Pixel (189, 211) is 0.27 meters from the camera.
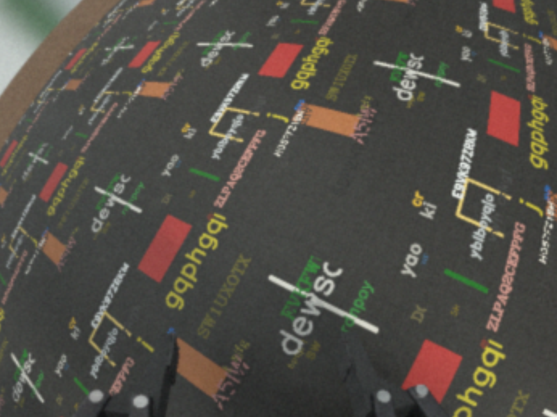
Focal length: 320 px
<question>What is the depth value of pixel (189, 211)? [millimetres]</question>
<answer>270 mm.</answer>
